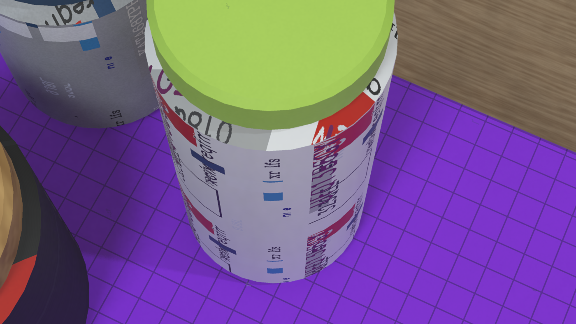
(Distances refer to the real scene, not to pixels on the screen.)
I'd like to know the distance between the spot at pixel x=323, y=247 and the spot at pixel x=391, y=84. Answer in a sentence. It's about 89 millimetres.
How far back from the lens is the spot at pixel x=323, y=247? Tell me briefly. Estimated at 349 millimetres.
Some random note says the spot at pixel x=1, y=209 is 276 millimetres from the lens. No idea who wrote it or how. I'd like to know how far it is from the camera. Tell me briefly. Somewhere near 278 millimetres.
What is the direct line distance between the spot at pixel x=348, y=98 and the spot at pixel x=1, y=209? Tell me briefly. About 98 millimetres, straight-line.
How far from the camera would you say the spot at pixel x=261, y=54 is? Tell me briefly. Depth: 245 millimetres.
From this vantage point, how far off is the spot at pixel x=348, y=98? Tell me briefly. Estimated at 252 millimetres.
